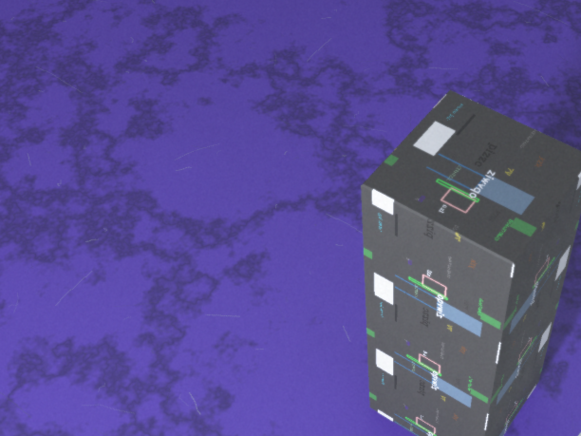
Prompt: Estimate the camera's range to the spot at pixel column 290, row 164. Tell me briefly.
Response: The z-distance from the camera to the spot at pixel column 290, row 164 is 672 millimeters.

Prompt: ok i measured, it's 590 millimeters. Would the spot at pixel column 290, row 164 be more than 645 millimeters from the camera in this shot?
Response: No.

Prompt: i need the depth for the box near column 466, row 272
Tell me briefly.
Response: The box near column 466, row 272 sits 340 millimeters from the camera.

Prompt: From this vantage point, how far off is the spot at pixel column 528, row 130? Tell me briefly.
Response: The spot at pixel column 528, row 130 has a depth from the camera of 357 millimeters.

